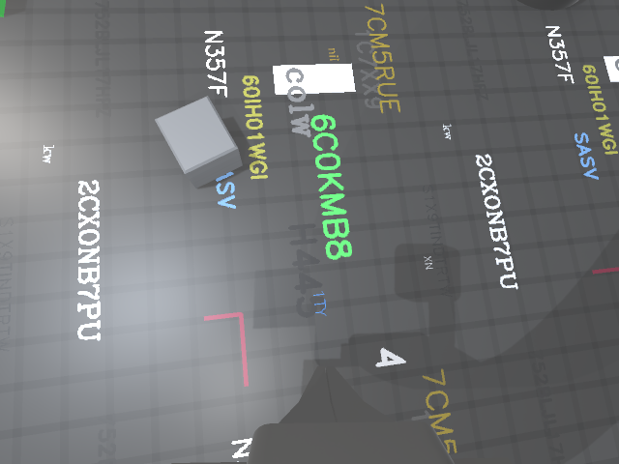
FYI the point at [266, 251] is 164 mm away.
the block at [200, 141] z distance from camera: 146 mm
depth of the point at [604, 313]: 178 mm
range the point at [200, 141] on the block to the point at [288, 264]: 71 mm
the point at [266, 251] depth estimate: 164 mm
